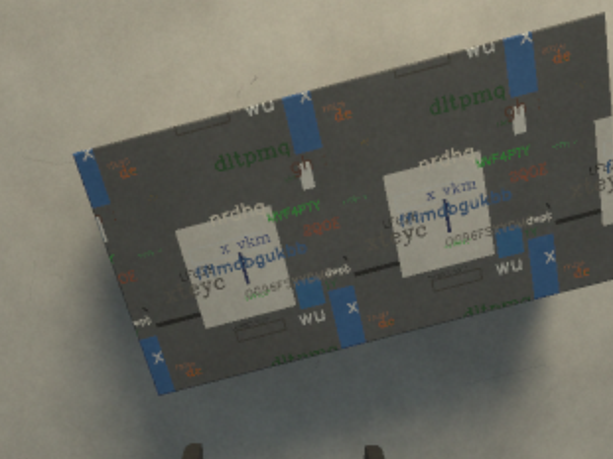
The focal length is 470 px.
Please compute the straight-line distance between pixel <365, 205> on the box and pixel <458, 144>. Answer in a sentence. From pixel <365, 205> on the box to pixel <458, 144> it is 4 cm.
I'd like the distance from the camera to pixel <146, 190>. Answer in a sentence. The z-distance from the camera to pixel <146, 190> is 17.6 cm.
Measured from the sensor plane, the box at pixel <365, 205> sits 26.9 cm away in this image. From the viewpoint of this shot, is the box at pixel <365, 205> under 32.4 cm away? Yep.
